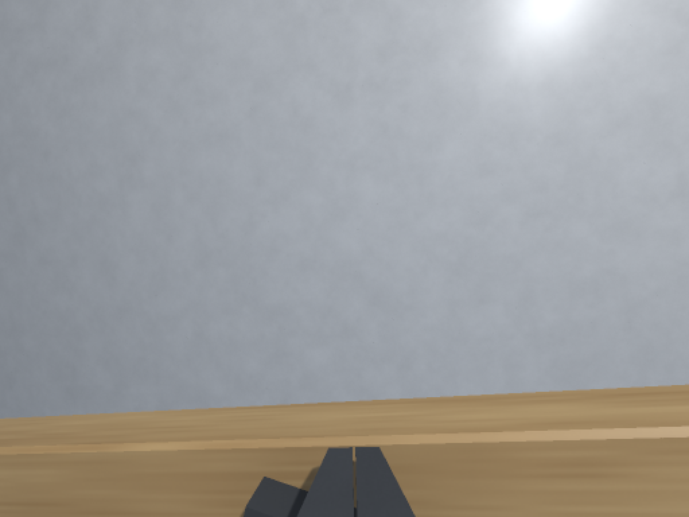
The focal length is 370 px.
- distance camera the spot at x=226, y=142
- 802 millimeters
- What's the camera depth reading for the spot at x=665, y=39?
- 636 millimeters
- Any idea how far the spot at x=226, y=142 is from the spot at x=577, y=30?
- 709 millimeters
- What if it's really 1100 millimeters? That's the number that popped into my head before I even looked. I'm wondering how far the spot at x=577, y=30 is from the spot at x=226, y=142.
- 709 millimeters
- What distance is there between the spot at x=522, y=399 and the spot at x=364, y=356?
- 669 millimeters
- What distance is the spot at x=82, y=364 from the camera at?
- 918 millimeters
